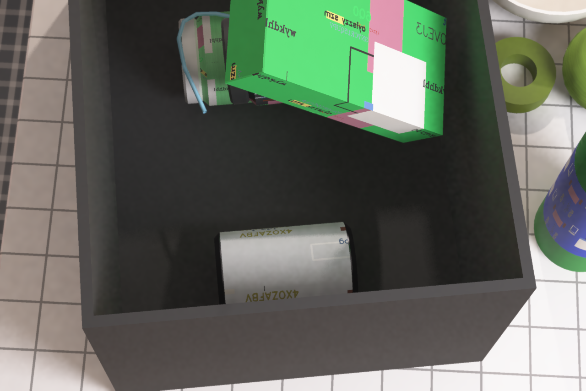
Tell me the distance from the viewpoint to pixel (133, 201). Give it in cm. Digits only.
108.8
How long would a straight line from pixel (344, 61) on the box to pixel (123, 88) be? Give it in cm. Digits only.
30.9
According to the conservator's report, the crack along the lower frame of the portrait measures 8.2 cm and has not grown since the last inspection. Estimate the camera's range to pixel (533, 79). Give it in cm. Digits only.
113.6
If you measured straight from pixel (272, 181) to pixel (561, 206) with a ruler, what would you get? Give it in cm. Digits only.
25
